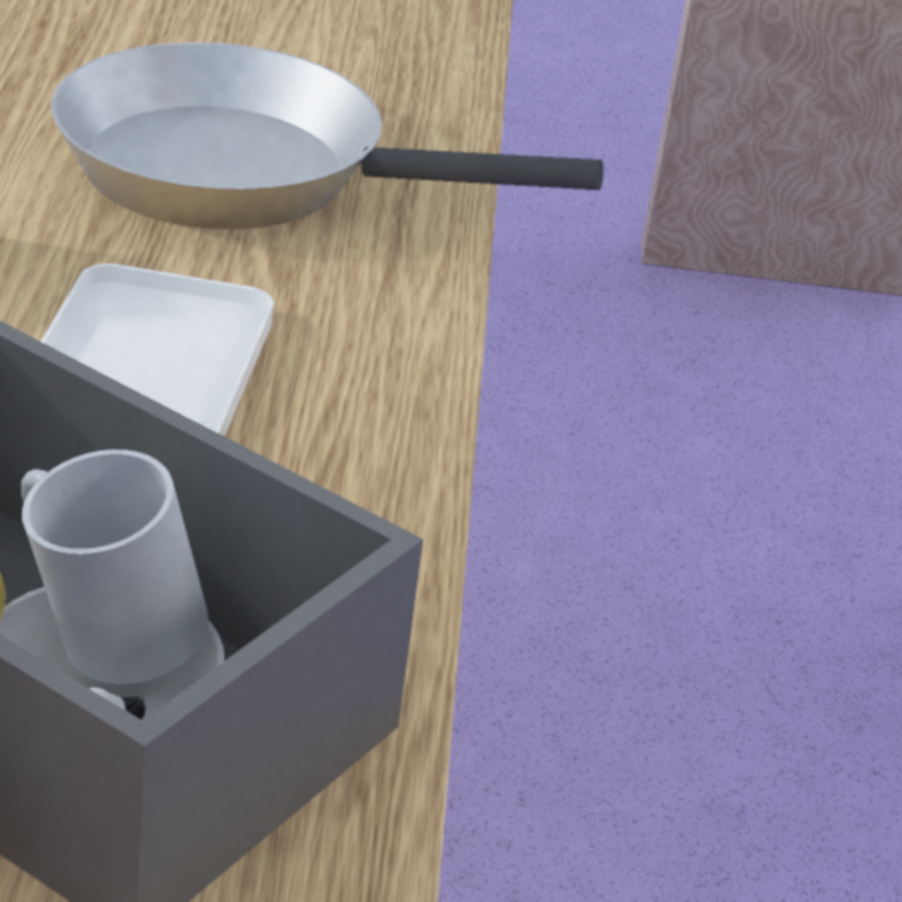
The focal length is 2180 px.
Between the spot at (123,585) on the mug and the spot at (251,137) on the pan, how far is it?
Just about 67.8 cm.
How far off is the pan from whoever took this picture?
164.7 cm.
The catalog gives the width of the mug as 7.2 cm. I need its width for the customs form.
You said it's 7.2 cm.
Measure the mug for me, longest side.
It's 11.5 cm long.
